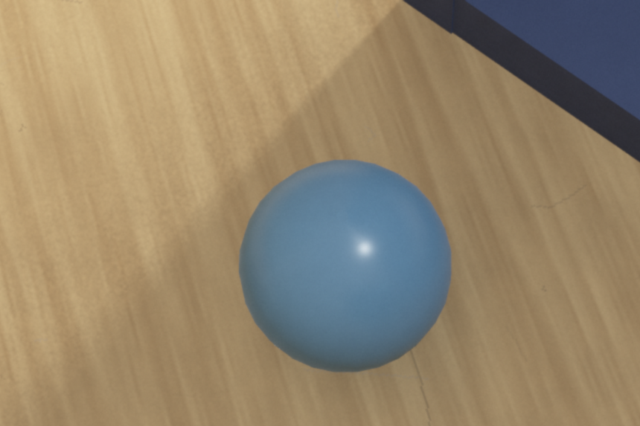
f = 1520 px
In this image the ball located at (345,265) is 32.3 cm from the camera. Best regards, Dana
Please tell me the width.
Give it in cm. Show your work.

Distance ≈ 32.3 cm, as given
Edges: (239, 266), (451, 266)
Span in pixels = 451 − 239 = 212 px
Actual span = distance × span in pixels ÷ focal length = 32.3 × 212 ÷ 1520 = 4.5 cm
